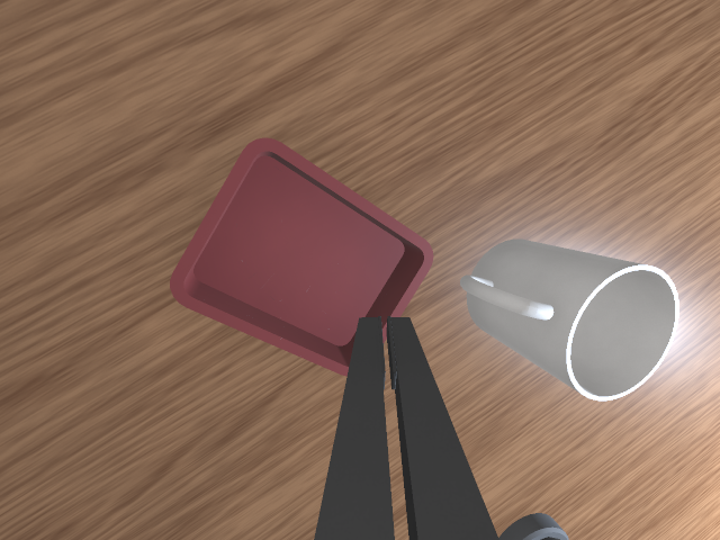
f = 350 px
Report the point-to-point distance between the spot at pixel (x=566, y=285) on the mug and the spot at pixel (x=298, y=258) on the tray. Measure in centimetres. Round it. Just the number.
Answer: 17
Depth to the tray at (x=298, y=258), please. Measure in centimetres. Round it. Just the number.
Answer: 24
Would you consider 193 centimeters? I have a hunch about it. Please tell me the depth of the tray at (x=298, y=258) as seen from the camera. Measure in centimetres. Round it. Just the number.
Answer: 24
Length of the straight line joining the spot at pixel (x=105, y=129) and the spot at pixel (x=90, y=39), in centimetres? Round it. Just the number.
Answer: 4
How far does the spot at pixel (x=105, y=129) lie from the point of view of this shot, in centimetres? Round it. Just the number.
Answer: 19
